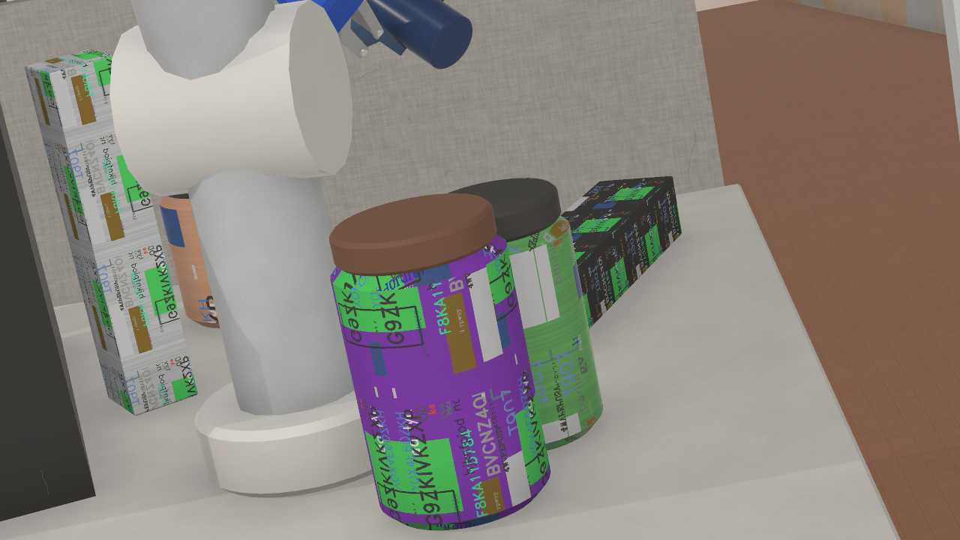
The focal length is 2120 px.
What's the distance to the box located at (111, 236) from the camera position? ~115 centimetres
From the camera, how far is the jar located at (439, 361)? ~91.3 centimetres
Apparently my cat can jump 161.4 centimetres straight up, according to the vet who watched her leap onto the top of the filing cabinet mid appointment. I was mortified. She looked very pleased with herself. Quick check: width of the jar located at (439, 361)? ~7.8 centimetres
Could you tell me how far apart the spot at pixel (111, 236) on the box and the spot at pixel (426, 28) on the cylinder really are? ~24.6 centimetres
